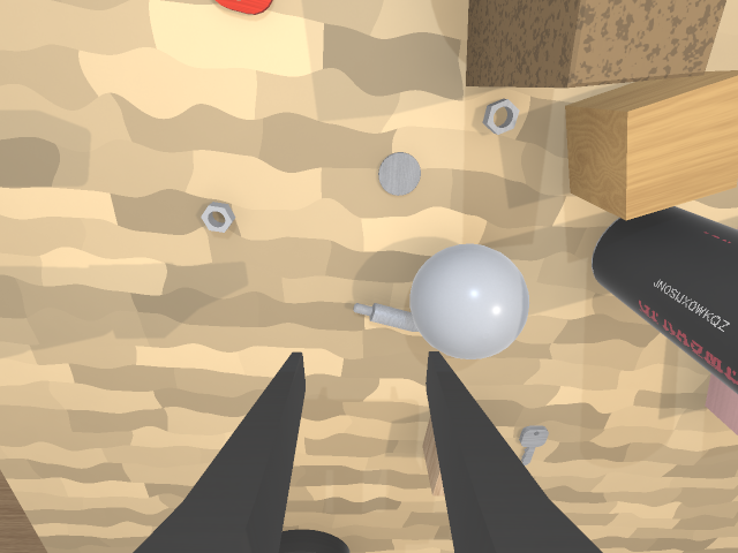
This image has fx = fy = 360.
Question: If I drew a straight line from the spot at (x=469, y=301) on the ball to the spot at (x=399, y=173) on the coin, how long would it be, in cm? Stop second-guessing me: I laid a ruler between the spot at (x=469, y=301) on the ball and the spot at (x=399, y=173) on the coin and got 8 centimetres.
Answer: 8 centimetres

